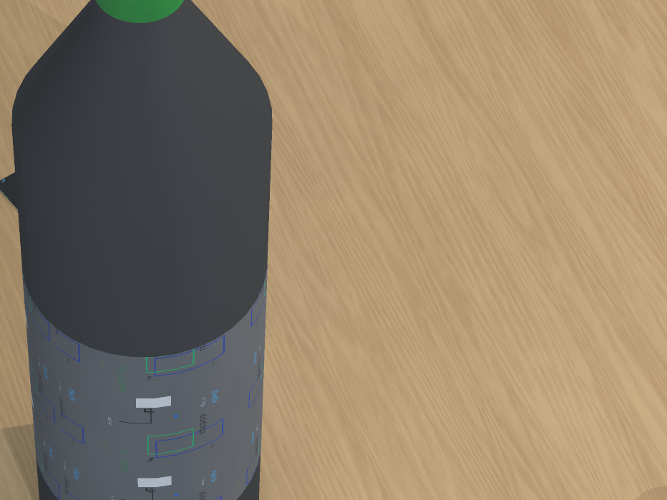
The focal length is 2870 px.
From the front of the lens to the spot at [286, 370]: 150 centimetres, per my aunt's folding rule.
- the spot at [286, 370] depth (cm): 150
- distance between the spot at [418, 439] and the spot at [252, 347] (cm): 19.5
